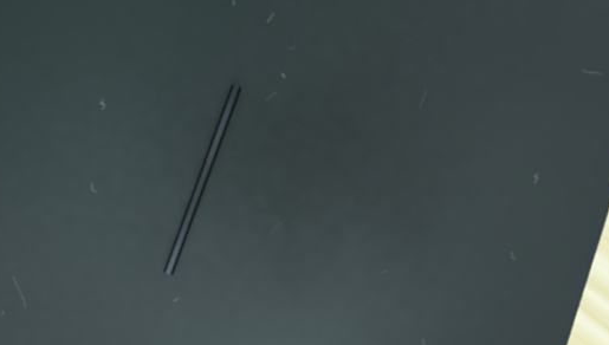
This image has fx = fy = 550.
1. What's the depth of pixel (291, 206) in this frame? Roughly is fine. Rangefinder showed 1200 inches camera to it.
1200 inches can't be right. It looks like about 8 inches.
